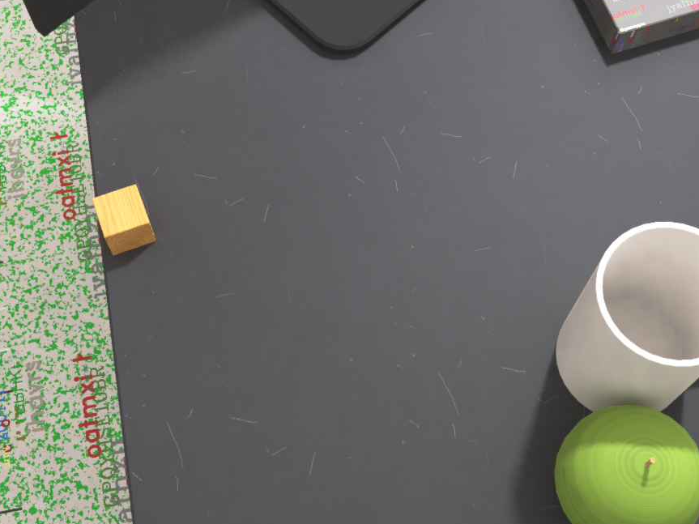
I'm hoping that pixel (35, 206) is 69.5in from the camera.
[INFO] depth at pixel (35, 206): 57.8in
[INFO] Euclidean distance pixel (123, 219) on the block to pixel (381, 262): 6.3in
